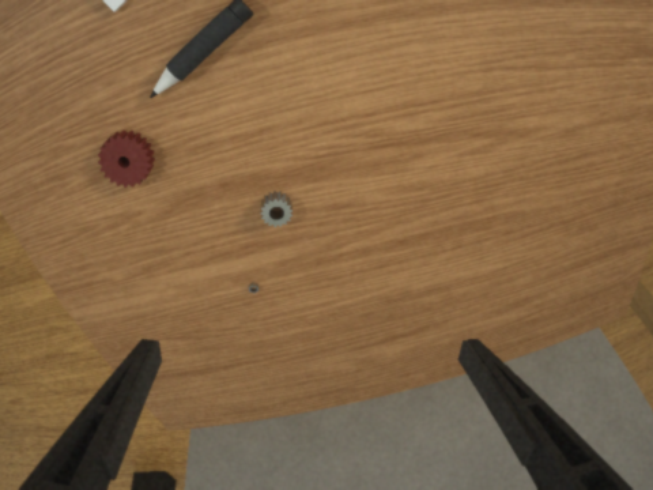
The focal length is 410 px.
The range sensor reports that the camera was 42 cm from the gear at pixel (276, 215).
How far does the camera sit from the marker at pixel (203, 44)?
The depth is 30.1 cm.

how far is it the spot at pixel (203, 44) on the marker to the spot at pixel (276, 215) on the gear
I get 18.9 cm.

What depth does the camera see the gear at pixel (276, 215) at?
The depth is 42 cm.

